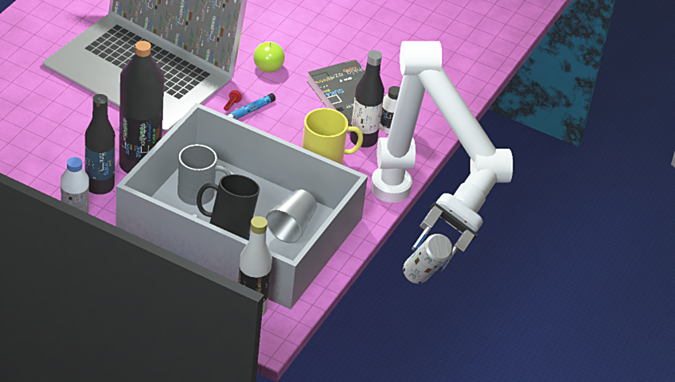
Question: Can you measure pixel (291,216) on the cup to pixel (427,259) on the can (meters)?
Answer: 0.4 meters

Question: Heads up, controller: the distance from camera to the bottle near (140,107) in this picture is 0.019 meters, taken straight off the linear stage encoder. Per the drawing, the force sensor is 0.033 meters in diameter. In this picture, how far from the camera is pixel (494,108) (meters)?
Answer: 5.3 meters

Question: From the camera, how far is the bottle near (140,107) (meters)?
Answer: I think there's been a mix-up: it looks like 3.7 meters, not 0.019 meters.

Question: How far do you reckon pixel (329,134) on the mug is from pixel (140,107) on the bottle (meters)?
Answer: 0.4 meters

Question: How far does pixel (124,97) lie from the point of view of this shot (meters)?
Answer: 3.7 meters

